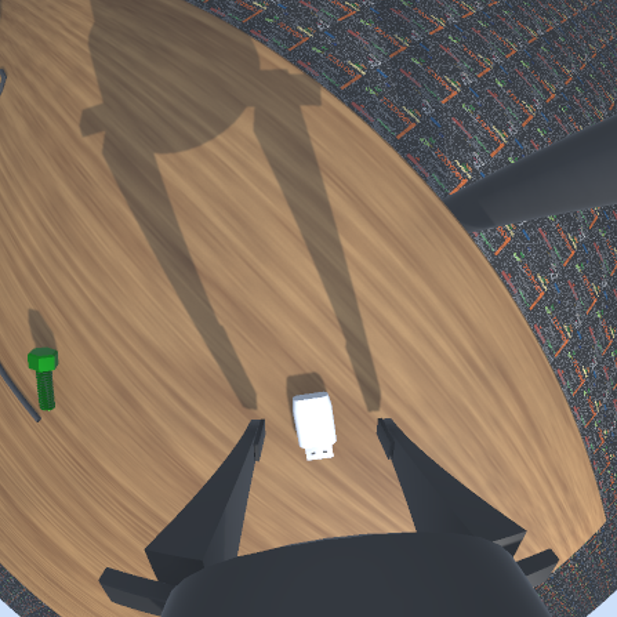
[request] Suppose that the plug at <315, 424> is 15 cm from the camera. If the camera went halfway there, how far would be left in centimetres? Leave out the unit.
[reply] 7.5
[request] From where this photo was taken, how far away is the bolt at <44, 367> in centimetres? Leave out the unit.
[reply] 13.9
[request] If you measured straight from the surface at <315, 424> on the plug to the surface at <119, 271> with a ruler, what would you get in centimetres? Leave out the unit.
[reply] 13.2
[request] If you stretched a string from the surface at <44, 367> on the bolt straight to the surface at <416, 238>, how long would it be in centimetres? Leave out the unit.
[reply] 22.1
